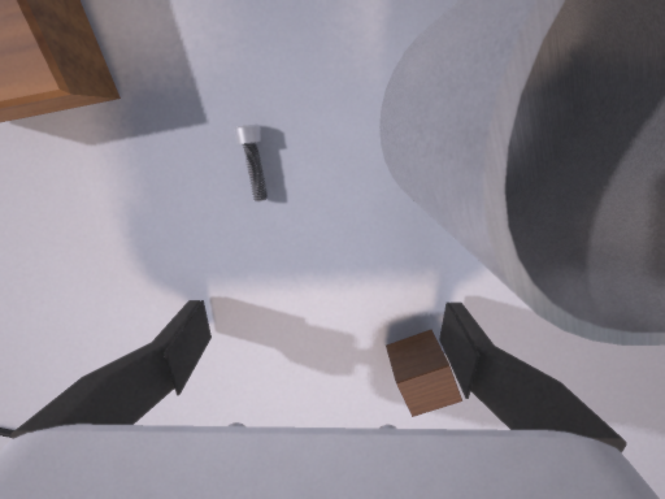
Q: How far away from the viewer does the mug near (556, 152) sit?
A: Seen from the camera, the mug near (556, 152) lies at a depth of 0.116 meters.
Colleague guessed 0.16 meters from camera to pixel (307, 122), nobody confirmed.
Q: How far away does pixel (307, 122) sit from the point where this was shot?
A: The camera is separated from pixel (307, 122) by 0.112 meters.
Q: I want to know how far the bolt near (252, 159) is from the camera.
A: Relative to the camera, the bolt near (252, 159) sits at a depth of 0.111 meters.
